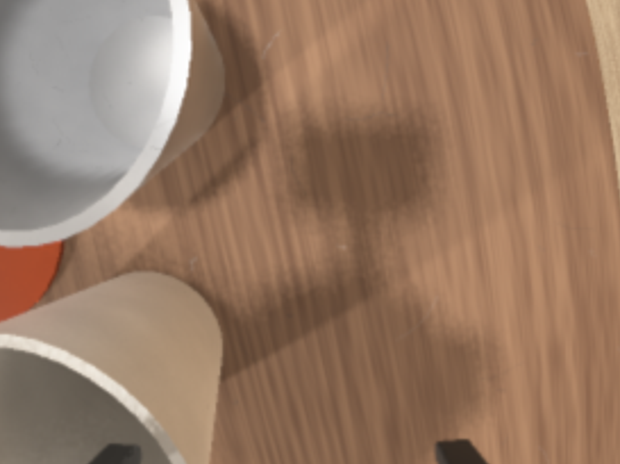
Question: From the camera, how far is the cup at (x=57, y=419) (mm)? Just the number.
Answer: 175

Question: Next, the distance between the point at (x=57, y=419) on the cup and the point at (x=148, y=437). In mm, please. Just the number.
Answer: 33

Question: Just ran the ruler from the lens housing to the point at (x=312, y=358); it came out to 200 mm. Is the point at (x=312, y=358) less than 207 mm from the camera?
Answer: Yes.

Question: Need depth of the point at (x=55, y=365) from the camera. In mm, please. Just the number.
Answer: 175

